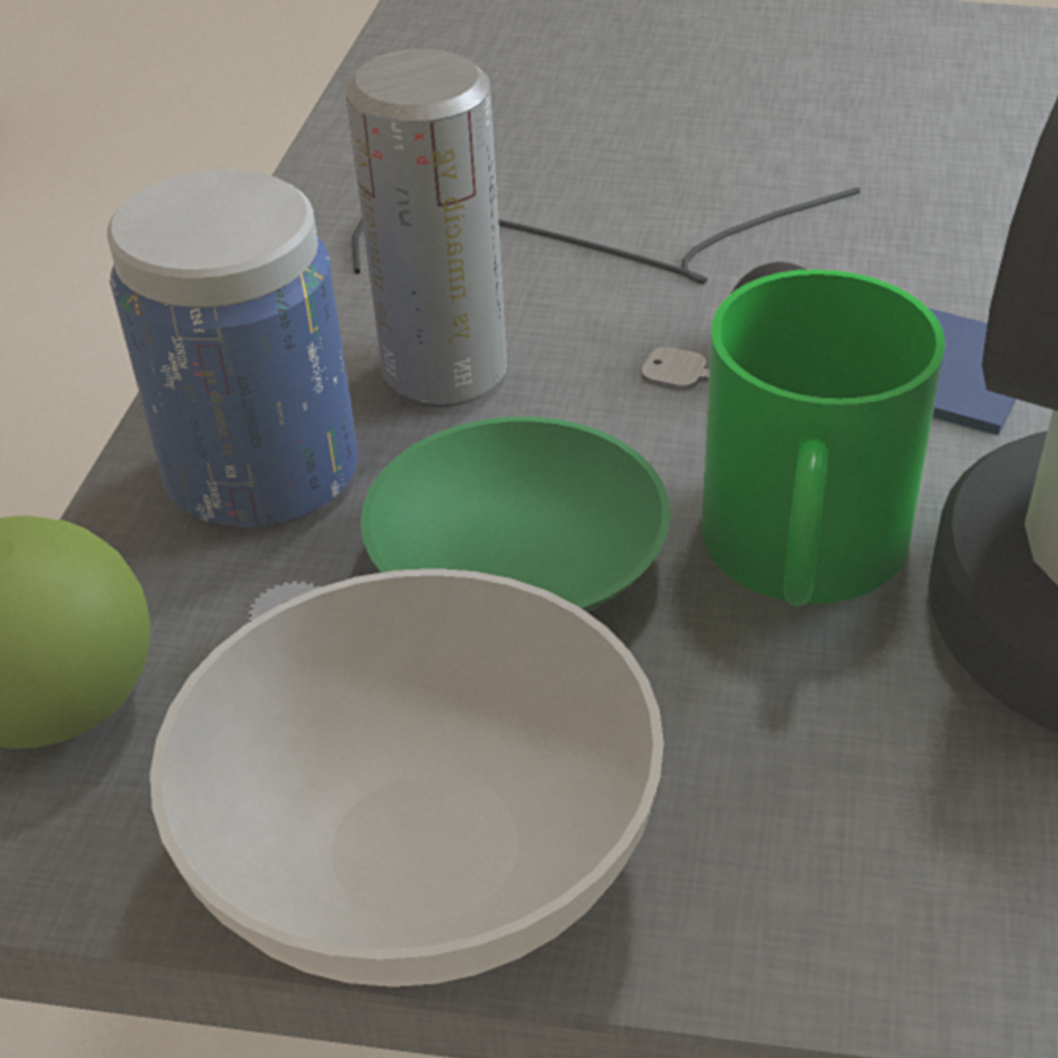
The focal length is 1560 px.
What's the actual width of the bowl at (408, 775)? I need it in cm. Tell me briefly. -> The width of the bowl at (408, 775) is 14.5 cm.
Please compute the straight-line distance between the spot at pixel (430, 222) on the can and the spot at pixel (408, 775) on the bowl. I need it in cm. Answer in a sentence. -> A straight line from the spot at pixel (430, 222) on the can to the spot at pixel (408, 775) on the bowl would be 21.6 cm long.
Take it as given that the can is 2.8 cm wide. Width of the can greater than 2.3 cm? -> yes
